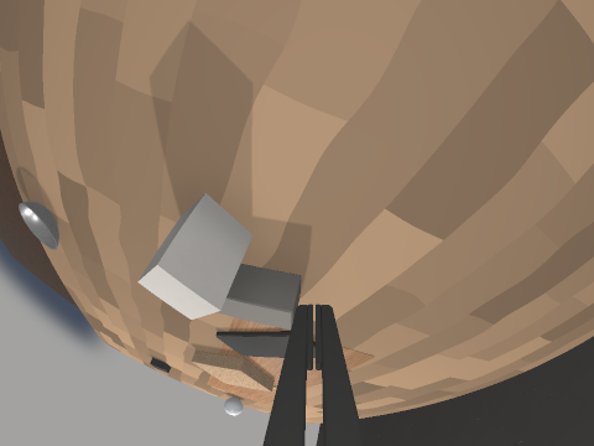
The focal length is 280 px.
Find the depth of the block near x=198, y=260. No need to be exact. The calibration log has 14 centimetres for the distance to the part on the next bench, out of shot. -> Around 18 centimetres.
